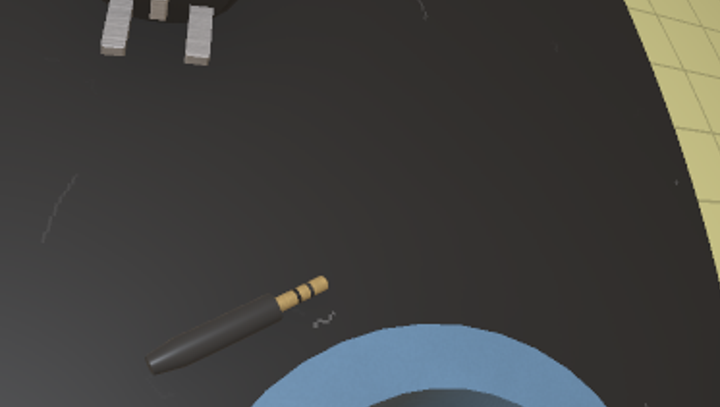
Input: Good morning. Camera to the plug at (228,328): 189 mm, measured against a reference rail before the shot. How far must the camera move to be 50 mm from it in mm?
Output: 139 mm
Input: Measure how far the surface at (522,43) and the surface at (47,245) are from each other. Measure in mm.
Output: ~223 mm
